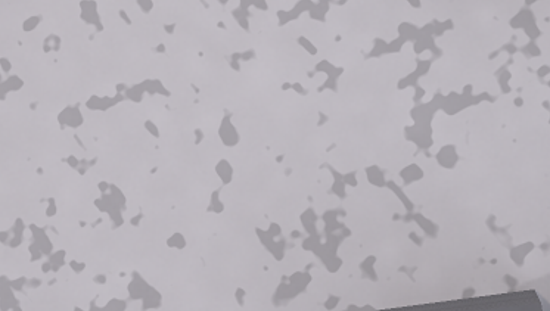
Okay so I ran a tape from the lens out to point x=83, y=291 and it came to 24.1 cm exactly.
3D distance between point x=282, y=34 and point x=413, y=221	5 cm
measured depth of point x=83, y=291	24.1 cm
